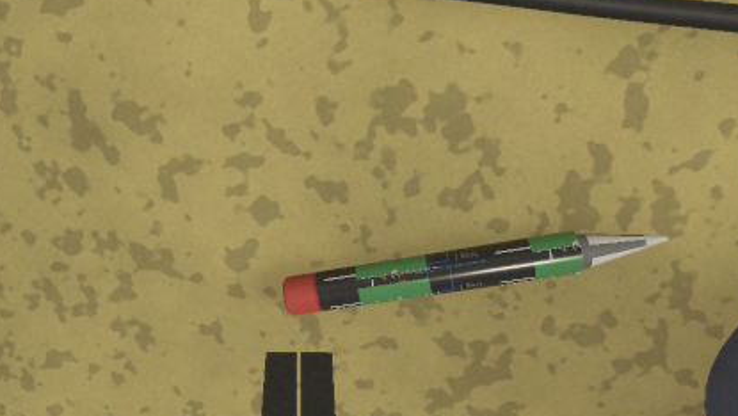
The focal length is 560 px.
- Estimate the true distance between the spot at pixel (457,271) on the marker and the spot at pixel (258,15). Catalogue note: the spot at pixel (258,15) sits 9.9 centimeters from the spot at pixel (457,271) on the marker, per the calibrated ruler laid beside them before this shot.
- 9.9 centimeters
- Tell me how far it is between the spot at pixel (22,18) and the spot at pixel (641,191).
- 20.2 centimeters
